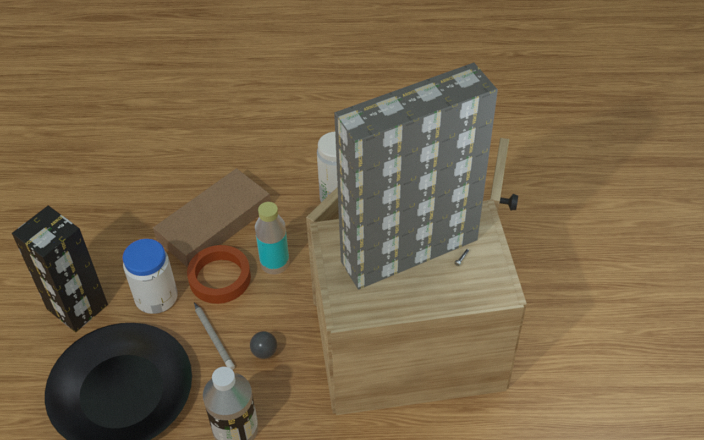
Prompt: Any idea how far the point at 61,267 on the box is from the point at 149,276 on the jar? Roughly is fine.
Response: Estimated: 13 centimeters.

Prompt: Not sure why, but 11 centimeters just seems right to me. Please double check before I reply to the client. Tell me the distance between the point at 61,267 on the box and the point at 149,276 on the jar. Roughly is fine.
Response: approx 13 centimeters

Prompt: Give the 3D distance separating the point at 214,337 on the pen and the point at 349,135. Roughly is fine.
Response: Somewhere around 55 centimeters.

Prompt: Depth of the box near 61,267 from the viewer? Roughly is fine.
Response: It's about 143 centimeters away.

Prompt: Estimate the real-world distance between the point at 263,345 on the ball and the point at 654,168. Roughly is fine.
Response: Roughly 78 centimeters in a straight line.

